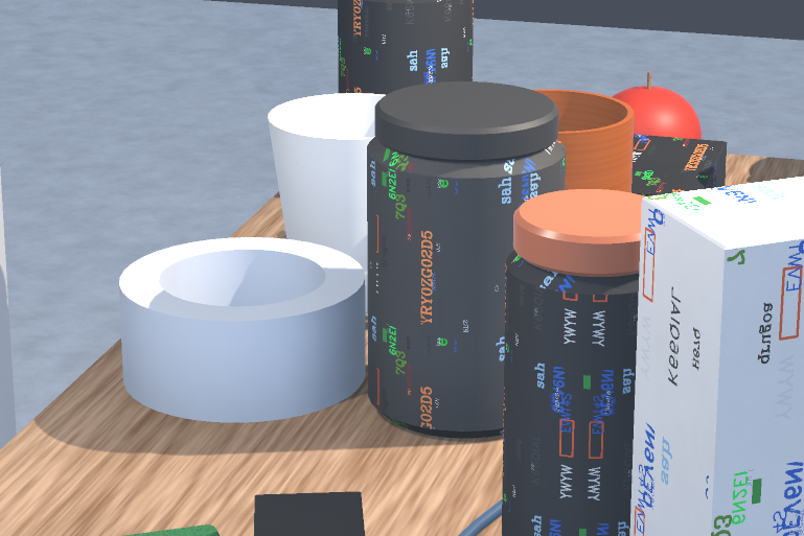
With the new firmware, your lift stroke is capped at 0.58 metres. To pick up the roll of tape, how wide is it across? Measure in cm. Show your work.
Distance from the camera ~ 99.0 cm
Edges: (121, 332), (363, 327)
Size in the image = sqrt((363 - 121)**2 + (332 - 327)**2) = 242 px
Focal length ~ 2190 px
Real size = distance from the camera * size in the image / focal length = 99.0 * 242 / 2190 = 10.9 cm
